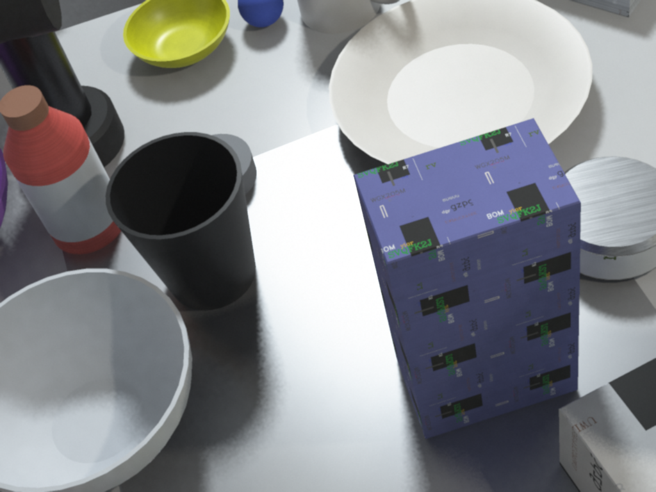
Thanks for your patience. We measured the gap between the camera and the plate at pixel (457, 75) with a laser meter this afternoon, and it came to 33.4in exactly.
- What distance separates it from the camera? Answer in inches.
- 33.4in
